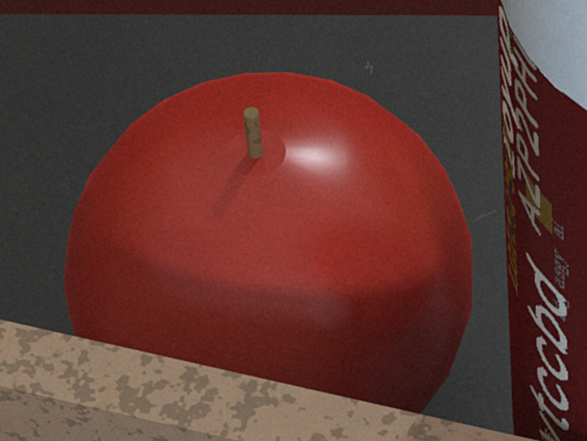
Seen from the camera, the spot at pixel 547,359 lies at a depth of 62 cm.
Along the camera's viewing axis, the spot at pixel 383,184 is 67 cm out.
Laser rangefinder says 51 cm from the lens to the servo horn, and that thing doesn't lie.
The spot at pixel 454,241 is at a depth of 68 cm.
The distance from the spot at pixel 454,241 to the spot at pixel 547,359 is 7 cm.
